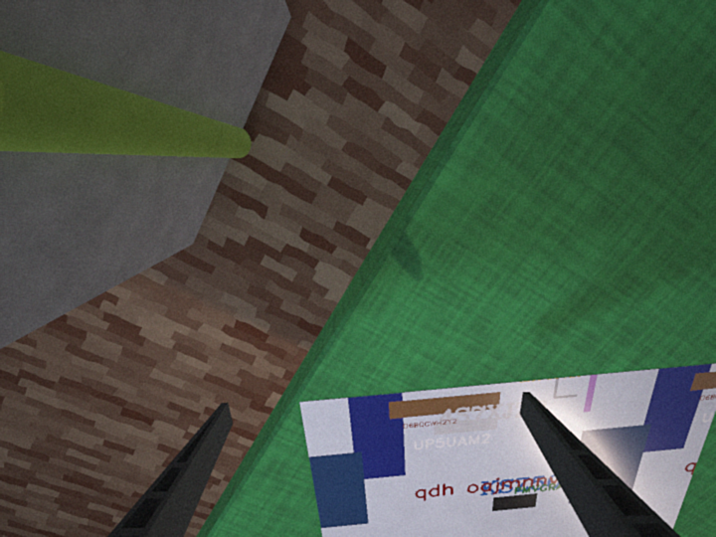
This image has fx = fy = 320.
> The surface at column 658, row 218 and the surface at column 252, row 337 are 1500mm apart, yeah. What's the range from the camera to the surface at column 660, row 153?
152mm.
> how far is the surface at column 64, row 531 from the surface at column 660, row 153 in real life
2944mm.
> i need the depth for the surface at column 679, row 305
179mm.
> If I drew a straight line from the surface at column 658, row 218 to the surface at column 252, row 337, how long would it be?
1500mm.
